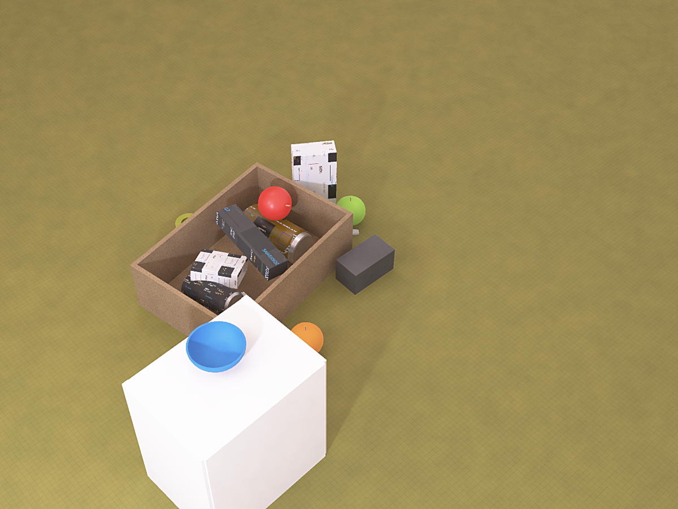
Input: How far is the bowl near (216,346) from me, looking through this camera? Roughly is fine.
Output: 1.4 metres.
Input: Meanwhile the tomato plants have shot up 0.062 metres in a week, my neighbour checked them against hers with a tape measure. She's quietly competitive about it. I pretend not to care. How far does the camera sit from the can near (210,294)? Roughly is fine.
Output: 1.8 metres.
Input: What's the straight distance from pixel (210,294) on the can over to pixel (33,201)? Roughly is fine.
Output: 0.6 metres.
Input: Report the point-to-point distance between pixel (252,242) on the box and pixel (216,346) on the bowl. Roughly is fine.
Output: 0.4 metres.
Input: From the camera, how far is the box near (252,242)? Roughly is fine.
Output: 1.8 metres.
